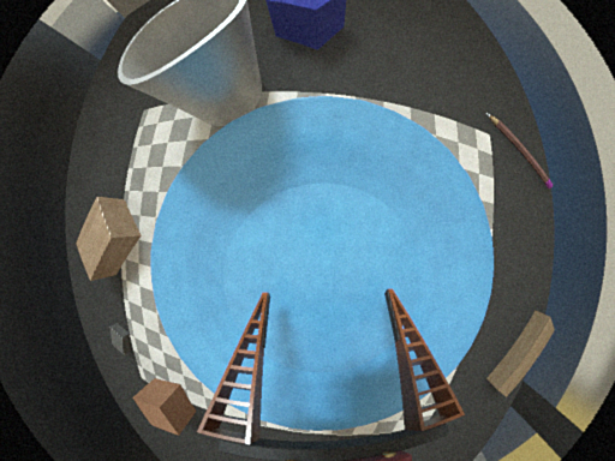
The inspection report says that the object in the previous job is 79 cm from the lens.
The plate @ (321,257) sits 12.8 cm from the camera.
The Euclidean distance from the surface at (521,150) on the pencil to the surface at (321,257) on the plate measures 21 cm.
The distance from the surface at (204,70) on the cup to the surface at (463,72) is 21.2 cm.
